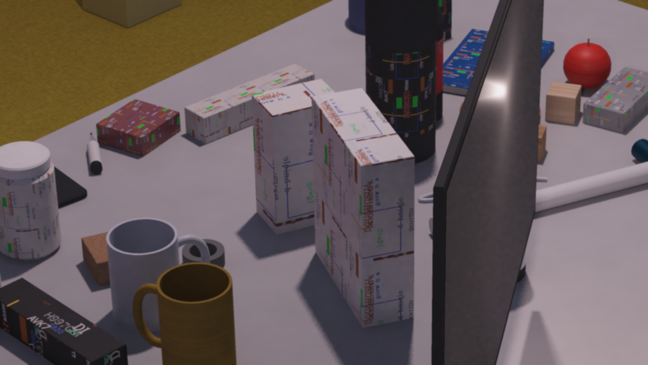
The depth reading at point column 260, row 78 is 2.53 m.
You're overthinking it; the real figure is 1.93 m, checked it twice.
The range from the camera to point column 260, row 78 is 1.93 m.
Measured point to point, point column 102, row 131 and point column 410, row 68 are 0.31 m apart.
